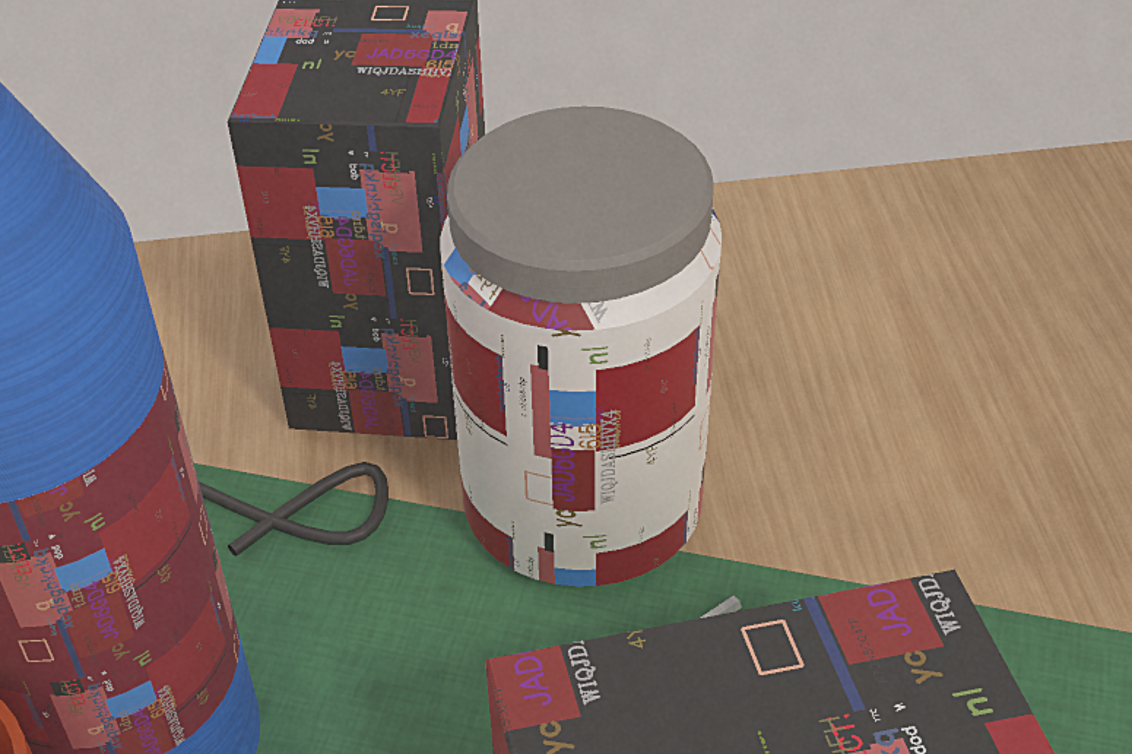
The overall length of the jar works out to 147 millimeters.
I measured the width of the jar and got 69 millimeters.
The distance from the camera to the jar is 387 millimeters.
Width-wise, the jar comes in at 69 millimeters.
